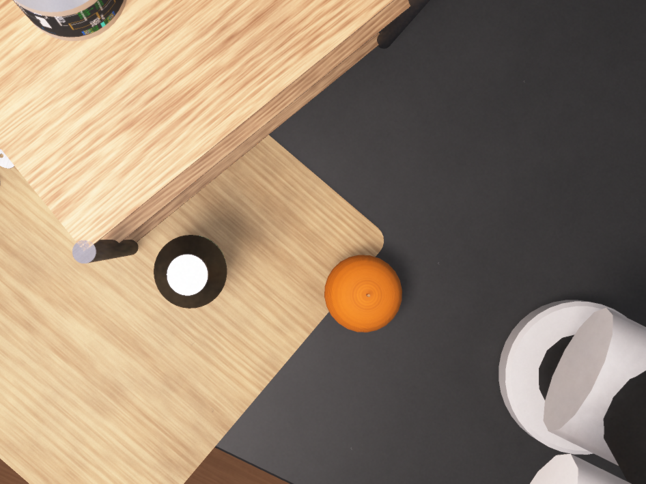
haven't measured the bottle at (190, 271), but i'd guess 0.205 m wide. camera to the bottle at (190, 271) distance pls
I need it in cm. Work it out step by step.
Real size ~ 5.8 cm
Opposite edges: (153, 271), (226, 271)
Size in the image = 226 - 153 = 73 px
Focal length ~ 1230 px
Depth = focal length * real size / size in the image = 1230 * 5.8 / 73 = 97.7 cm
